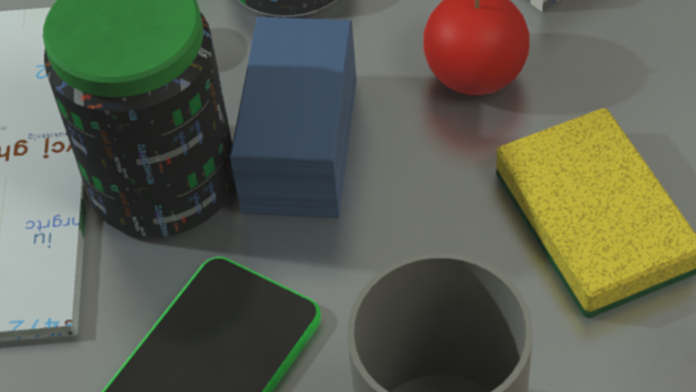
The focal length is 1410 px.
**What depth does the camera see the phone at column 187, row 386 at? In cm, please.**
75

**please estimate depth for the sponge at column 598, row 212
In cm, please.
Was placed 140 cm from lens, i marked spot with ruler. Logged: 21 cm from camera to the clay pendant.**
140

